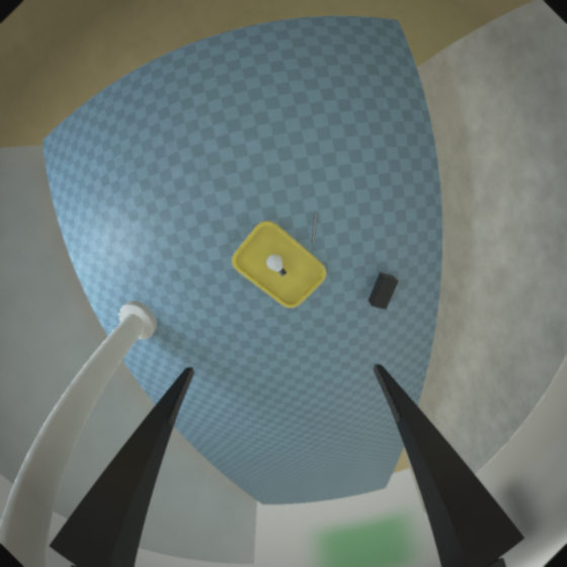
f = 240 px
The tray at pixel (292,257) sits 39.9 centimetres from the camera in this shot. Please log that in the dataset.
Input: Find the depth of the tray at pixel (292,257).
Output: 39.9 centimetres
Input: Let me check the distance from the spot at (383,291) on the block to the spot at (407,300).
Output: about 8.4 centimetres
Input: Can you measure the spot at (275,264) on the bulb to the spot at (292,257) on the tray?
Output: about 3.7 centimetres
